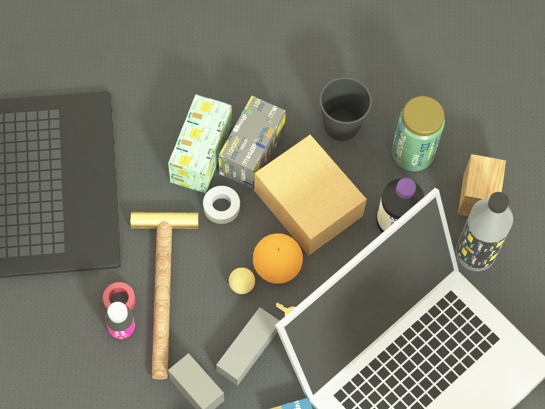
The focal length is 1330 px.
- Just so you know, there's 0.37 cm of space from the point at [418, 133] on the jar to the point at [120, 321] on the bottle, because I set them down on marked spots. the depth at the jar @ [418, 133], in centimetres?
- 213 cm
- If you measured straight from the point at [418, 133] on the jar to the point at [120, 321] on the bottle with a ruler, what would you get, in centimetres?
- Roughly 56 cm. The 0.37 cm figure must have the wrong number or unit.
